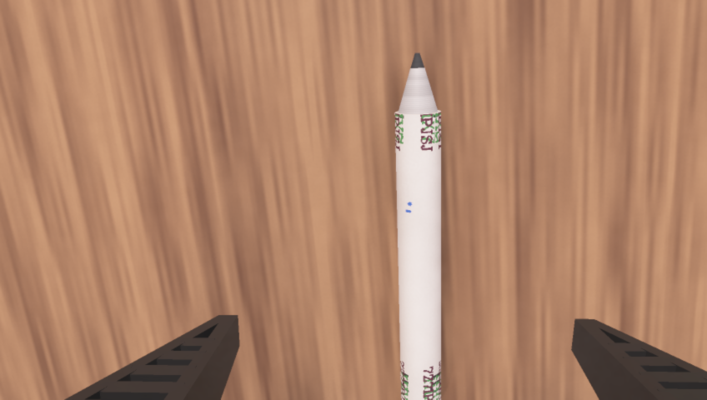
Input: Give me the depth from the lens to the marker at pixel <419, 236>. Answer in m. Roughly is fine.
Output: About 0.19m from the camera.
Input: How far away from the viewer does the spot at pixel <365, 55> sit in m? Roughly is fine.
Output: It's about 0.19m away.
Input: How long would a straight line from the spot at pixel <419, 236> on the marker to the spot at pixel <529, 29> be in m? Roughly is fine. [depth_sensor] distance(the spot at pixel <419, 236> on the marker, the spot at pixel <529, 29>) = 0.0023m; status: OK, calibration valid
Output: About 0.08m, going by the photo. Is 0.0023m a typo?
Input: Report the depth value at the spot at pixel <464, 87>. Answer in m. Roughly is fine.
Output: Estimated at 0.19m.
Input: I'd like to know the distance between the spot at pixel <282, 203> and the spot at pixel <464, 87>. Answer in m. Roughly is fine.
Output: My estimate is 0.08m.
